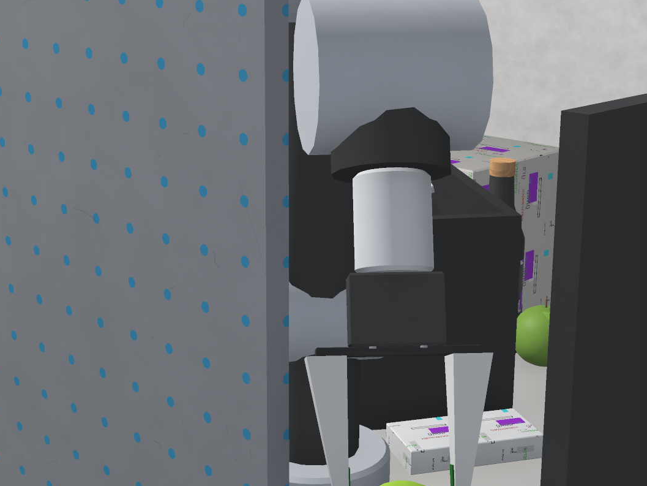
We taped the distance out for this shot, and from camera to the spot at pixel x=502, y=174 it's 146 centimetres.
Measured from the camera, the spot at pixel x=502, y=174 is 146 centimetres away.
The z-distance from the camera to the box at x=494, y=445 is 121 centimetres.
